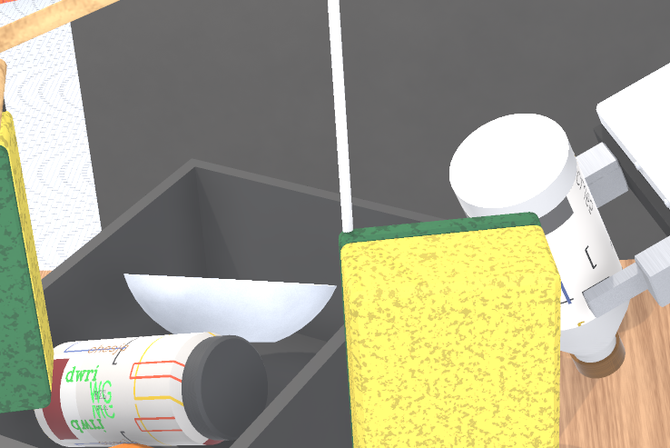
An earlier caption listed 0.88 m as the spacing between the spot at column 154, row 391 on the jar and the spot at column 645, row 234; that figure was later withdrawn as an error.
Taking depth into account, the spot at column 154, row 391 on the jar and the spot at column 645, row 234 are 0.7 m apart.
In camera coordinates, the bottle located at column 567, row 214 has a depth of 0.83 m.
